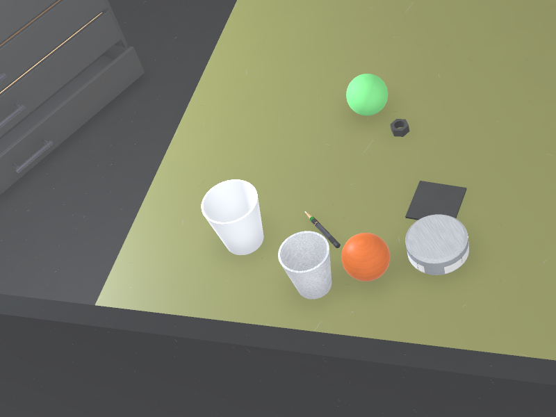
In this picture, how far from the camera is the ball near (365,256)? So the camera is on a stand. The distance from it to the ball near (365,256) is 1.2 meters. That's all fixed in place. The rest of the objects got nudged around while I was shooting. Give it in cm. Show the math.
Distance: about 120.0 cm, as given
Answer: 120.0 cm
